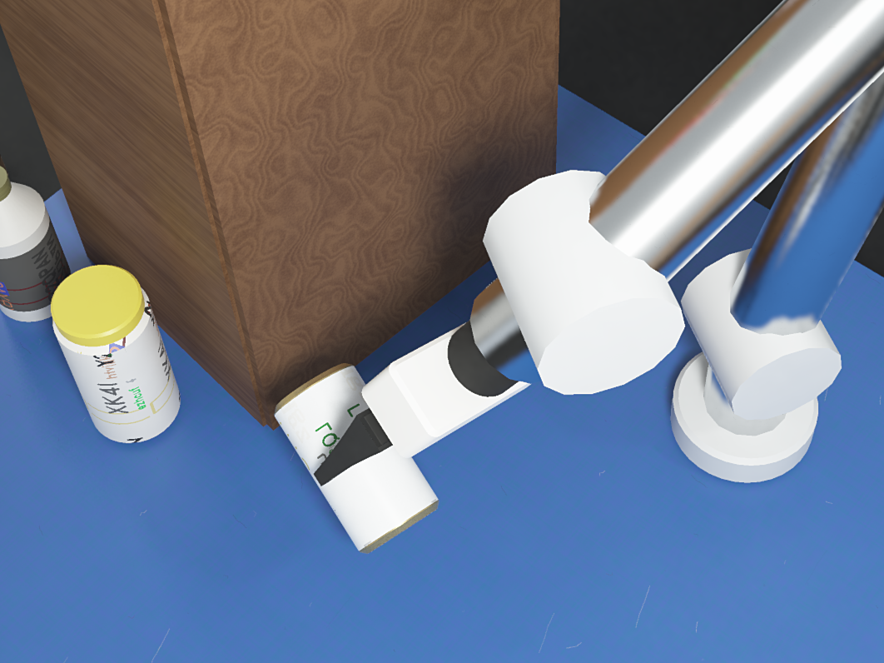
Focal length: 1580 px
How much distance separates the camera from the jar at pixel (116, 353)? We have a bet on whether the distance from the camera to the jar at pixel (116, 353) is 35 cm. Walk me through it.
Real span ≈ 6.9 cm
Edge pixels: (71, 368), (161, 338)
Span in the image = √((161 − 71)² + (368 − 338)²) = 95 px
Distance from the camera = focal length × real span ÷ span in the image = 1580 × 6.9 ÷ 95 = 114.8 cm
